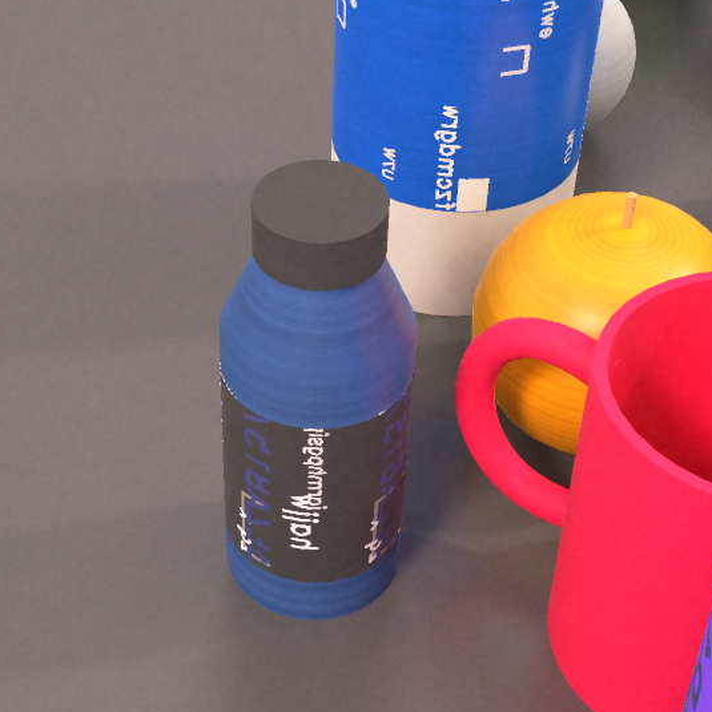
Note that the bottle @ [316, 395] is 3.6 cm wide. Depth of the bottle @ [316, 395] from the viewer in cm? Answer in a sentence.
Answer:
The distance from the camera to the bottle @ [316, 395] is 29.2 cm.
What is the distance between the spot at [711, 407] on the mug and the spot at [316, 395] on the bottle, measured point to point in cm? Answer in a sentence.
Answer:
The straight-line distance between the spot at [711, 407] on the mug and the spot at [316, 395] on the bottle is 8.9 cm.
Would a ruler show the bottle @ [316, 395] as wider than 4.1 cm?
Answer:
no
